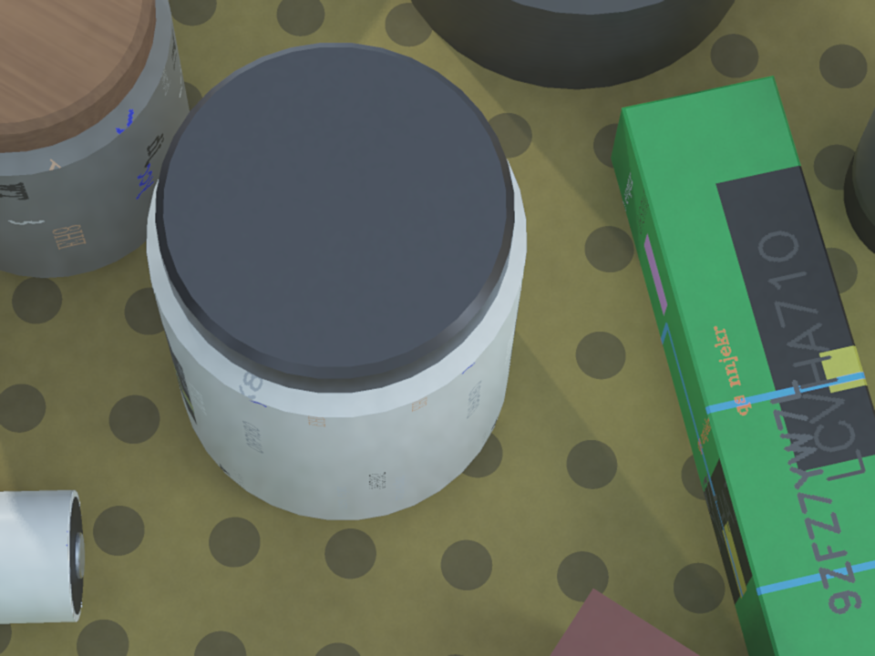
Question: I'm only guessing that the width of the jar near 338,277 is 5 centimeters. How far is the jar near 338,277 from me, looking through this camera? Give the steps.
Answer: Physical size ~ 8.5 cm
Endpoints: (147, 253), (518, 307)
Size in the image = sqrt((518 - 147)**2 + (307 - 253)**2) = 375 px
Focal length ~ 2570 px
Distance from the camera = focal length * physical size / size in the image = 2570 * 8.5 / 375 = 58.3 cm
